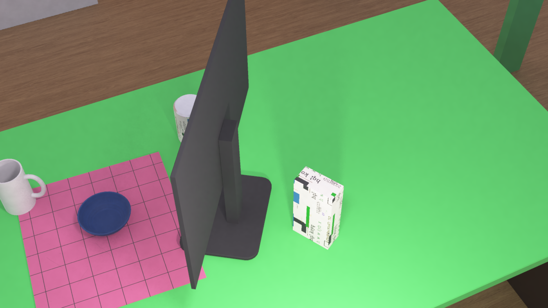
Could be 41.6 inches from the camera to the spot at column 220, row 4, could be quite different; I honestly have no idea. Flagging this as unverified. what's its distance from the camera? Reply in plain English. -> Depth: 134.3 inches.
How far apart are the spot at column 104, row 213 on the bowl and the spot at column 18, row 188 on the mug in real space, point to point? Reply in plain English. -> Around 7.4 inches.
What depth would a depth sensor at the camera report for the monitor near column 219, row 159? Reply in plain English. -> Roughly 53.4 inches from the viewpoint.
